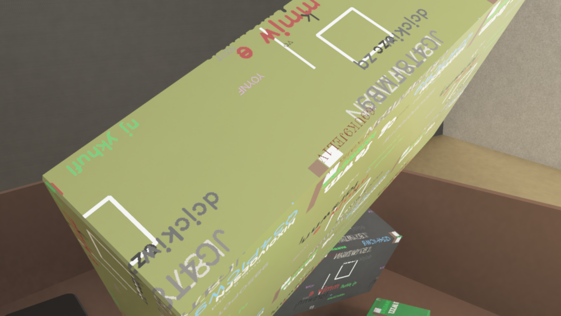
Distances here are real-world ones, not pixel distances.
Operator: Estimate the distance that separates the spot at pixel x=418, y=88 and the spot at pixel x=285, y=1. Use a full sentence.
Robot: Measured in 3D, the distance from the spot at pixel x=418, y=88 to the spot at pixel x=285, y=1 is 278.2 cm.
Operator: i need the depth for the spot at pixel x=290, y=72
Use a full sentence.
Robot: The distance from the camera to the spot at pixel x=290, y=72 is 16.6 cm.
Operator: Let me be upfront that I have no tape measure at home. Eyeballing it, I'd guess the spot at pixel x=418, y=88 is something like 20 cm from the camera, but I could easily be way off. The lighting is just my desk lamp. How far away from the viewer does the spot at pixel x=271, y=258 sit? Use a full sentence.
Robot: Relative to the camera, the spot at pixel x=271, y=258 sits at a depth of 17 cm.
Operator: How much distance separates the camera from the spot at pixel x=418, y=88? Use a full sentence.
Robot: Relative to the camera, the spot at pixel x=418, y=88 sits at a depth of 18.3 cm.
